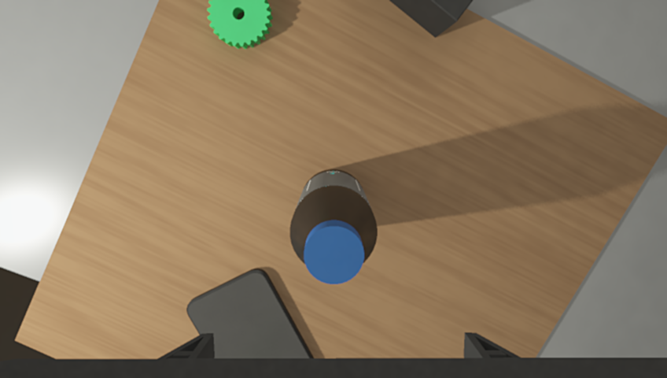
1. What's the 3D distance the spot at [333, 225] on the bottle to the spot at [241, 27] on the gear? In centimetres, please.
18.9 cm
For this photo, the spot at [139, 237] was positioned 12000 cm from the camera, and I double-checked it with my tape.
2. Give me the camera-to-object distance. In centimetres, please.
It looks closer to 37.8 cm, so I'd double-check that 12000 cm.
